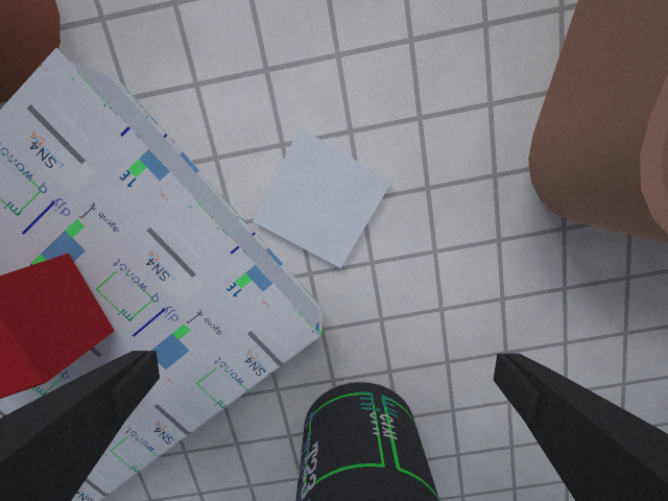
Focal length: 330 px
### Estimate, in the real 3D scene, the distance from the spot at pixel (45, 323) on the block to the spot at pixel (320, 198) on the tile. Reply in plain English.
approx 12 centimetres

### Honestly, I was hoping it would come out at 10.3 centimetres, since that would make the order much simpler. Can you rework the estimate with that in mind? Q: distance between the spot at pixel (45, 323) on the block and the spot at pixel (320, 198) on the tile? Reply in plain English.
My estimate is 12 centimetres.

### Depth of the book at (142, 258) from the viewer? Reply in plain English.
It's about 14.3 centimetres away.

